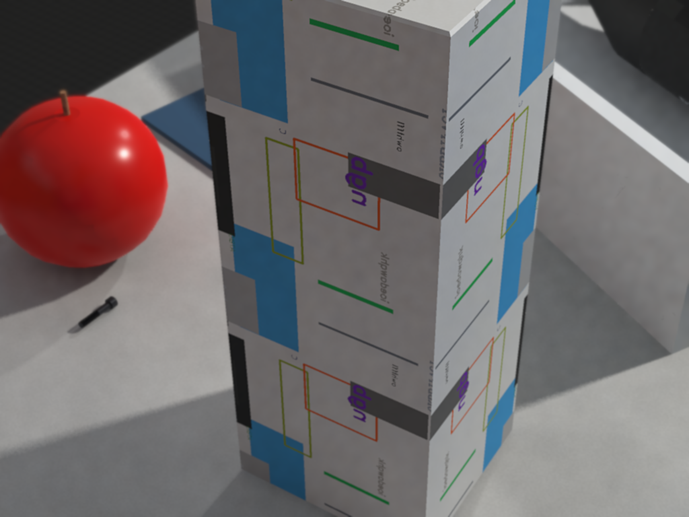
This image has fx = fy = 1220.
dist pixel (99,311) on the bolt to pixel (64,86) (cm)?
152.9 centimeters
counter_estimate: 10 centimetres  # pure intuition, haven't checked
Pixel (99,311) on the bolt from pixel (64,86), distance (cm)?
152.9 centimeters
